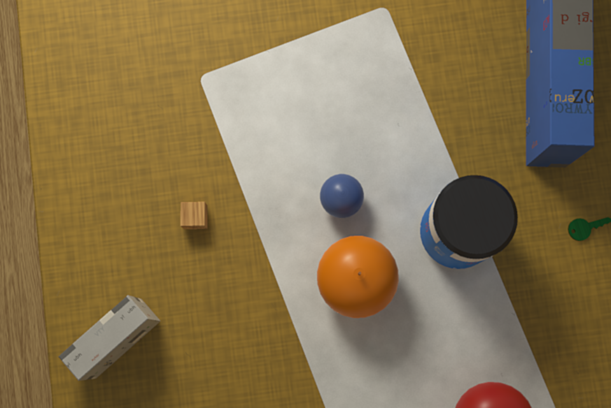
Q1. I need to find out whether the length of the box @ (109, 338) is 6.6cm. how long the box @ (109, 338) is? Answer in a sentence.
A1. I'd put the box @ (109, 338) at 9cm.

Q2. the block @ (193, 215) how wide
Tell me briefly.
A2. Probably around 2.5cm.

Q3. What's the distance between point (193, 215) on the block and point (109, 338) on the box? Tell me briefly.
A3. Around 14.3cm.

